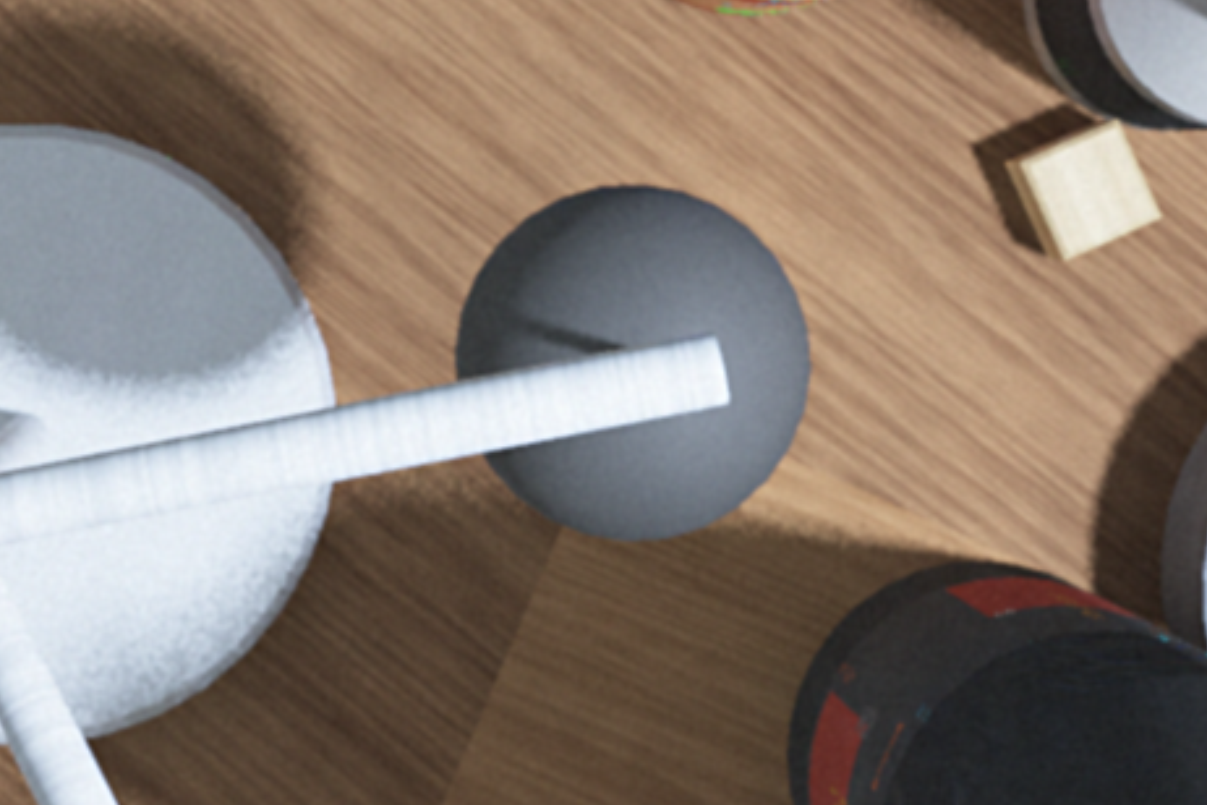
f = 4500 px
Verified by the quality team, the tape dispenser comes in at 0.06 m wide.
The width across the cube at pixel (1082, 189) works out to 0.03 m.
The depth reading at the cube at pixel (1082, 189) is 0.99 m.
